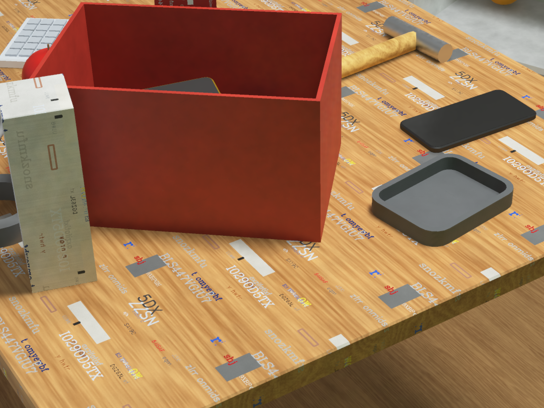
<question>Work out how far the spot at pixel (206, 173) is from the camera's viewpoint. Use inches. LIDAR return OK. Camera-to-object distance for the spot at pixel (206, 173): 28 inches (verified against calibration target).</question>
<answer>28 inches</answer>
